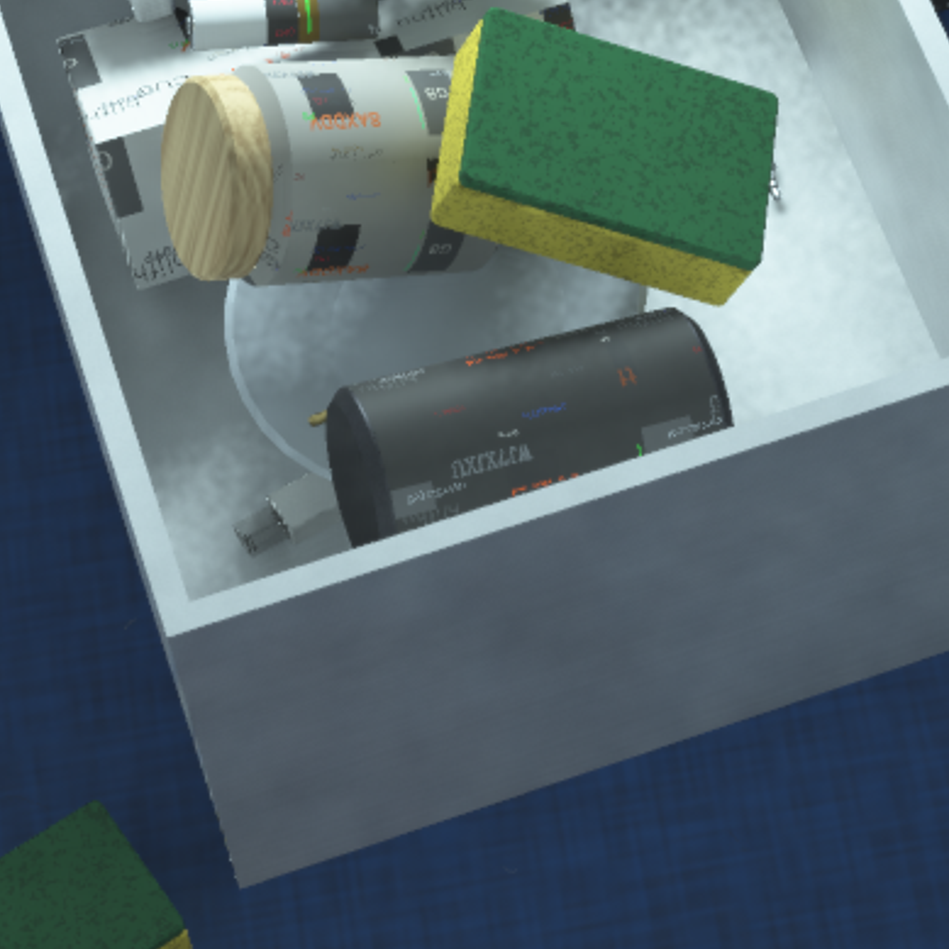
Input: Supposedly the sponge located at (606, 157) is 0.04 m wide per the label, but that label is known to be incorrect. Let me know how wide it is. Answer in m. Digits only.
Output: 0.08
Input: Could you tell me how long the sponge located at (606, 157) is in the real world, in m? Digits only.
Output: 0.11
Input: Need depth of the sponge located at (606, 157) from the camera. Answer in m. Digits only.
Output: 1.49
